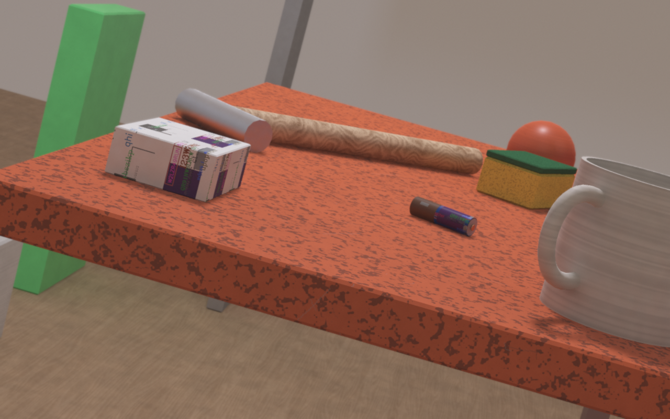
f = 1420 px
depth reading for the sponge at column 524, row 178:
1221 millimetres.
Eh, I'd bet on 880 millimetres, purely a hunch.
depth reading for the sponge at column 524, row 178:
1221 millimetres.
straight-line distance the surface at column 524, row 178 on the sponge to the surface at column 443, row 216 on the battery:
231 millimetres.
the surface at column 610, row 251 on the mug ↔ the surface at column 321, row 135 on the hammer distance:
452 millimetres.
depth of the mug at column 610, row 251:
806 millimetres.
